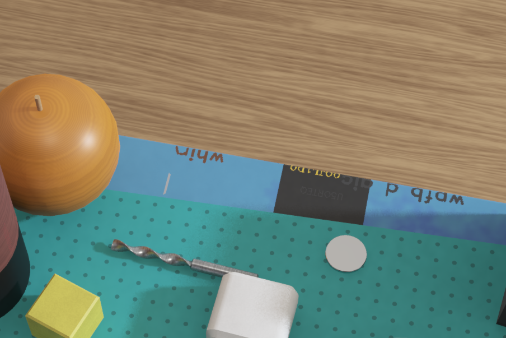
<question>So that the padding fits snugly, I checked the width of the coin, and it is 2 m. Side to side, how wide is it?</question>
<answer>Roughly 2 centimetres. The 2 m figure must have the wrong number or unit.</answer>
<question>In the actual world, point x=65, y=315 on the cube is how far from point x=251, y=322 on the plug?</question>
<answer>8.7 centimetres</answer>
